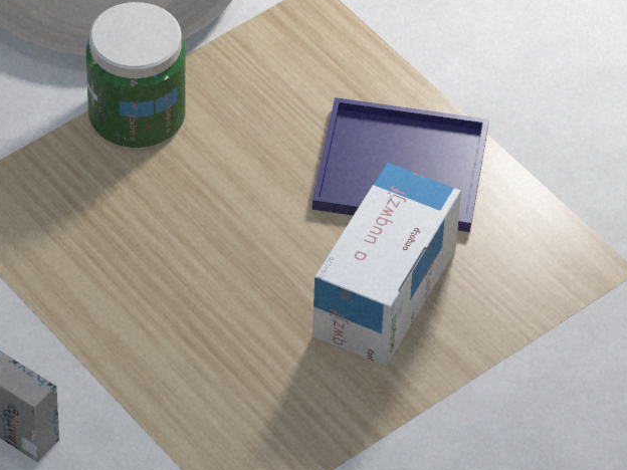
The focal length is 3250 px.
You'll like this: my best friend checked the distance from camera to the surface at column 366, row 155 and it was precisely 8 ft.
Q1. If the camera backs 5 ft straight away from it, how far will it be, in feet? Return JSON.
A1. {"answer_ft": 13}

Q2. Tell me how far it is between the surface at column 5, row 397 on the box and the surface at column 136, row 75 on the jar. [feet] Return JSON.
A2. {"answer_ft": 1}

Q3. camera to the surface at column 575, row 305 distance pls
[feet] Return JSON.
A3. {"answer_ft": 8}

